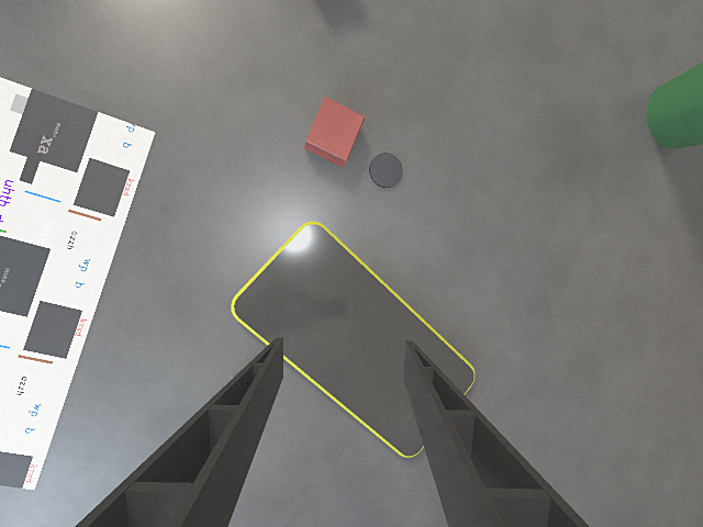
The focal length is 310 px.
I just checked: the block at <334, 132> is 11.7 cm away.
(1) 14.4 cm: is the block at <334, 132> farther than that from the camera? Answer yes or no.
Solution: no
